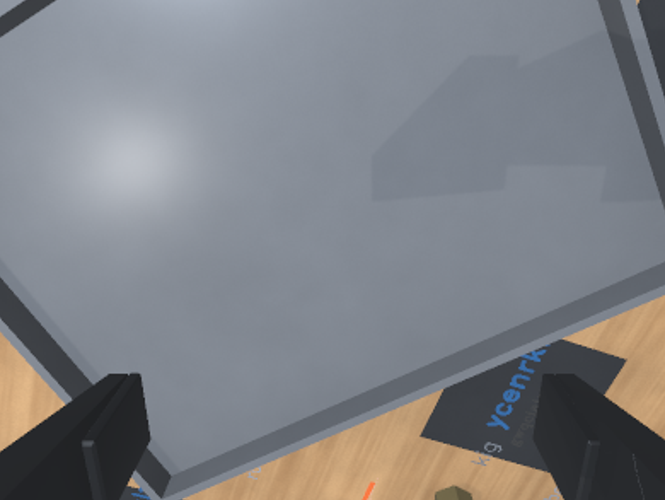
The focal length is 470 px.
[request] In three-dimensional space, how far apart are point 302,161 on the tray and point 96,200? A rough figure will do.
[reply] Straight line: 9 cm.
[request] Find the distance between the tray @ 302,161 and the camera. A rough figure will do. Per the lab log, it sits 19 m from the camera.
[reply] It looks closer to 19 cm, so I'd double-check that 19 m.
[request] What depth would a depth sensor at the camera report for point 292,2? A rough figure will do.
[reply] I'd estimate 16 cm.
